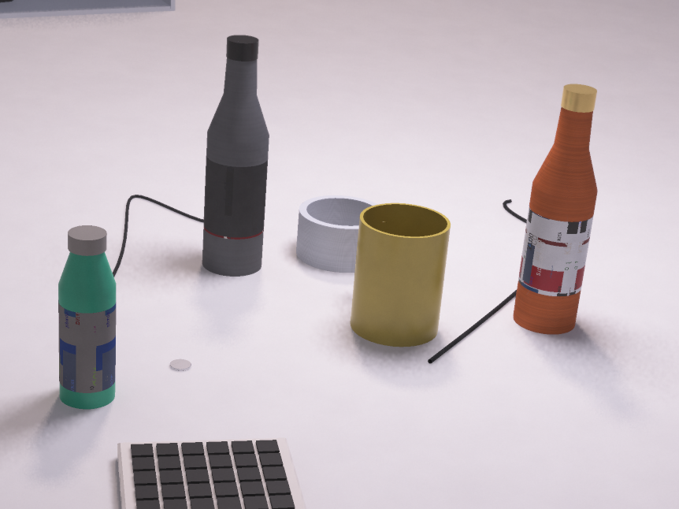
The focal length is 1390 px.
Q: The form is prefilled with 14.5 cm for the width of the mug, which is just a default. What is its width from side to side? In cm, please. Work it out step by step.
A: Depth ≈ 125.9 cm
Opposite edges: (354, 270), (444, 279)
Apparent size = √((444 − 354)² + (279 − 270)²) = 90 px
True size = depth × apparent size ÷ focal length = 125.9 × 90 ÷ 1390 = 8.2 cm
